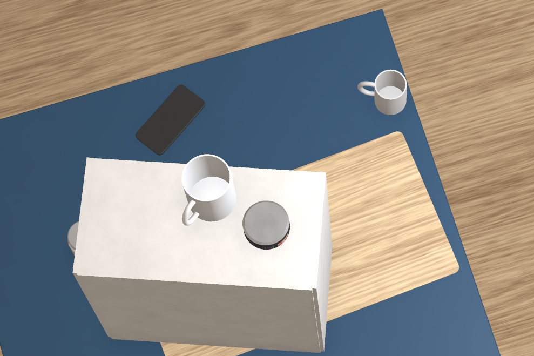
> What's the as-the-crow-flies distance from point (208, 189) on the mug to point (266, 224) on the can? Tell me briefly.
Going straight from point (208, 189) on the mug to point (266, 224) on the can covers 0.14 metres.
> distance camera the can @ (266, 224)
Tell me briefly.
Seen from the camera, the can @ (266, 224) lies at a depth of 3.33 metres.
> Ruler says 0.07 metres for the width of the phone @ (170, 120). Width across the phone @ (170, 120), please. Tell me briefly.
The span of the phone @ (170, 120) from edge to edge is 0.07 metres.
